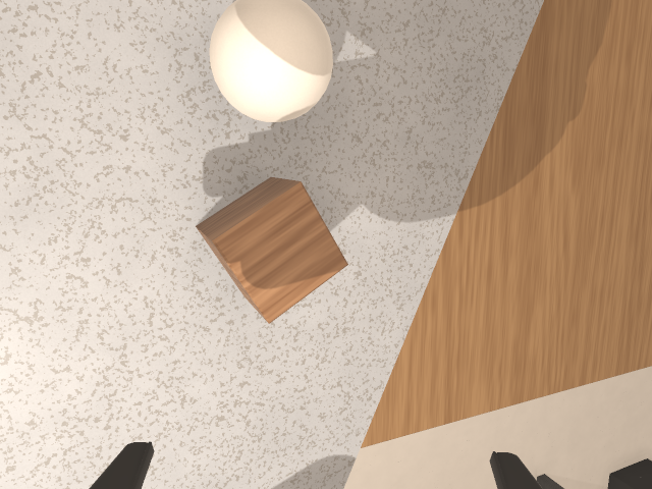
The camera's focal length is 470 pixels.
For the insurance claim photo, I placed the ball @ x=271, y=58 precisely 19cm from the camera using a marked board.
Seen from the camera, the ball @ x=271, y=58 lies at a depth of 19cm.
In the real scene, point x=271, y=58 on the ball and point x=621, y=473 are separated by 193cm, point to point.
